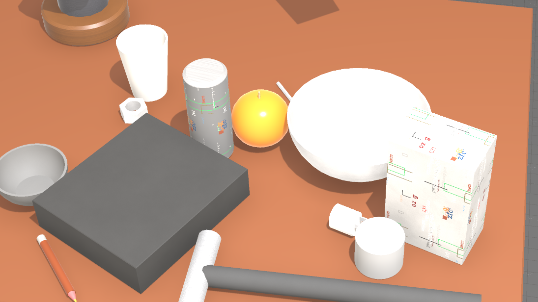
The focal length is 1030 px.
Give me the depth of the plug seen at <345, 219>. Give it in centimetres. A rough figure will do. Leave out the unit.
119
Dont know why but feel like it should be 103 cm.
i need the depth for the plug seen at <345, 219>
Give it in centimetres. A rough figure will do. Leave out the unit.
119
